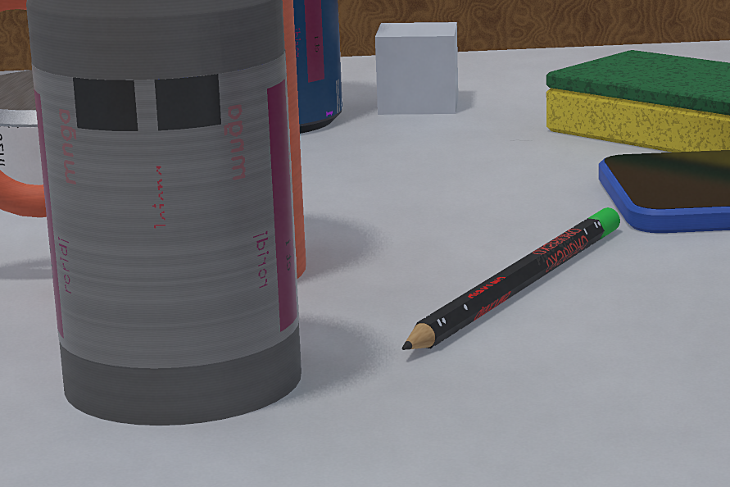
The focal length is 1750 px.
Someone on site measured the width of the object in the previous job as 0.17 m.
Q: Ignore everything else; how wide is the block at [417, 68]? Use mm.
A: approximately 34mm
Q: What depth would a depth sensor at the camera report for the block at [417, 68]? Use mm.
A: approximately 740mm
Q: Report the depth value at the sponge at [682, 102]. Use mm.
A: approximately 665mm
